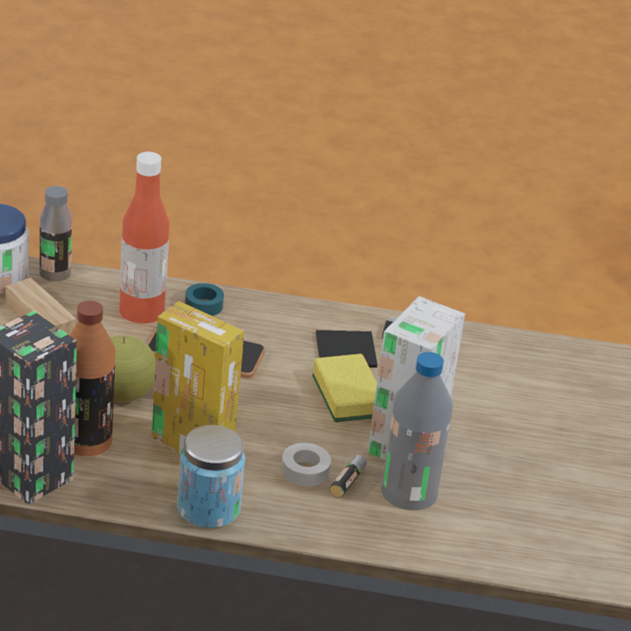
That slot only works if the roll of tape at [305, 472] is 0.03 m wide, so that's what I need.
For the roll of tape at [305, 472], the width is 0.06 m.
